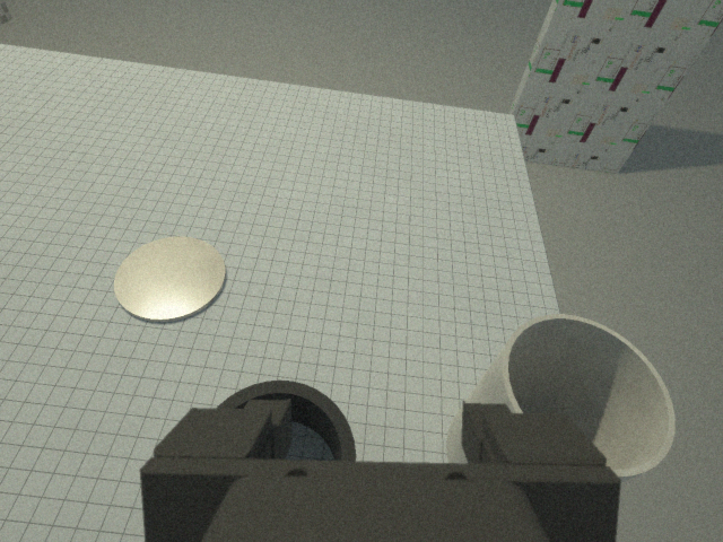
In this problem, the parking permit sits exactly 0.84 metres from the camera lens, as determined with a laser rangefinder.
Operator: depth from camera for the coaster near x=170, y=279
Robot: 0.372 metres
